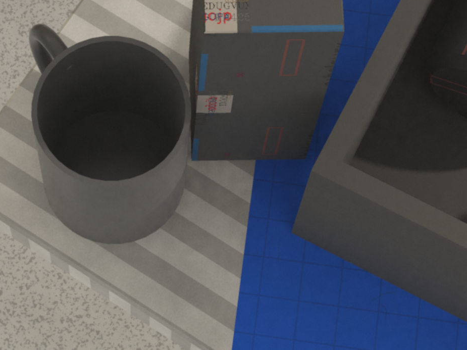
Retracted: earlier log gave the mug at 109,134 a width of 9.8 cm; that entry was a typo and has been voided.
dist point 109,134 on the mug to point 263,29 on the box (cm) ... 21.1
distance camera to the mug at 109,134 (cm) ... 98.8
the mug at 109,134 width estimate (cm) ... 8
